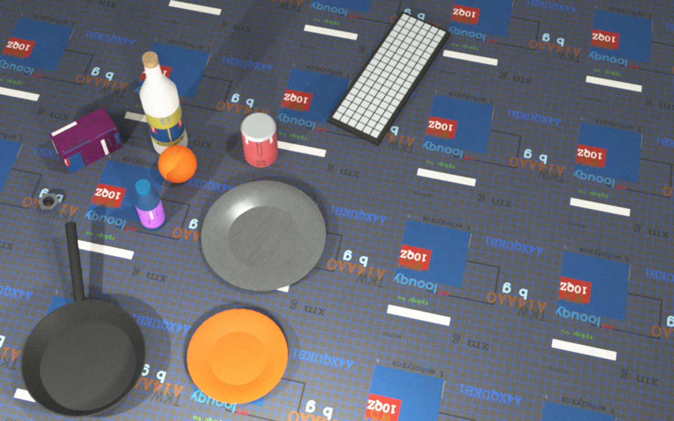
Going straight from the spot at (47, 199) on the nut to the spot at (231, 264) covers 0.43 metres.
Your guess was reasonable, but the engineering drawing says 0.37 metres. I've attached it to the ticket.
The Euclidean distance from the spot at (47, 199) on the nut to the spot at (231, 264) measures 0.37 metres.
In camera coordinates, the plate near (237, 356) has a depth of 1.73 metres.
